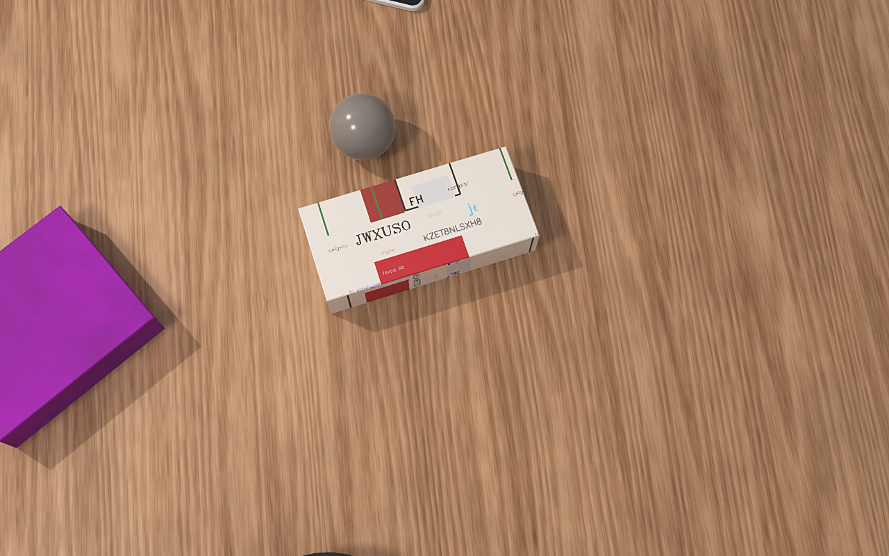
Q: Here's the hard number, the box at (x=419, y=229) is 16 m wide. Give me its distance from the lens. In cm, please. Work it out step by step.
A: 16 m can't be right, so I'll go by the picture.
True span ≈ 9.0 cm
Endpoints: (404, 177), (436, 280)
Span in the image = √((436 − 404)² + (280 − 177)²) = 108 px
Focal length ≈ 1070 px
Depth = focal length × true span ÷ span in the image = 1070 × 9.0 ÷ 108 = 89.2 cm
